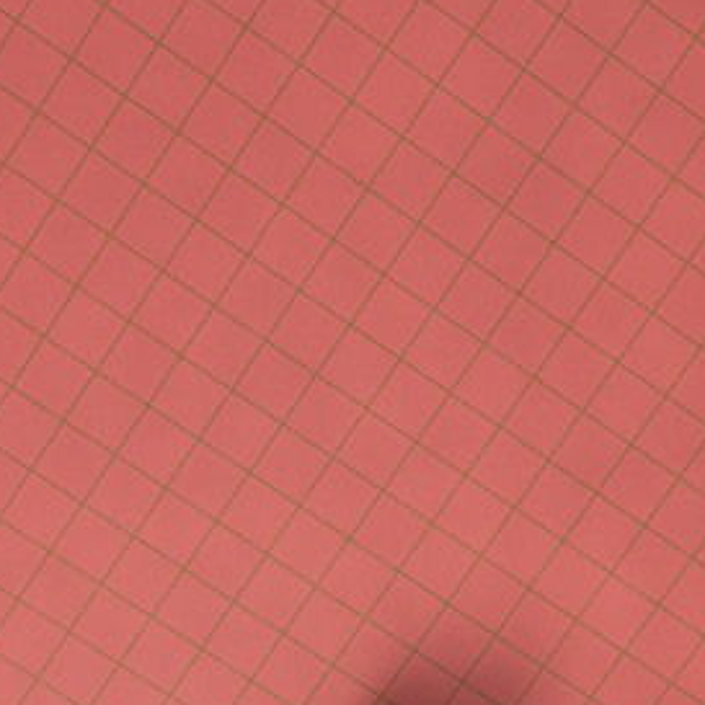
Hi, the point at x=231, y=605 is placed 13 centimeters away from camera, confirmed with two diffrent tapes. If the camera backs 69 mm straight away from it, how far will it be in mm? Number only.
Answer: 199
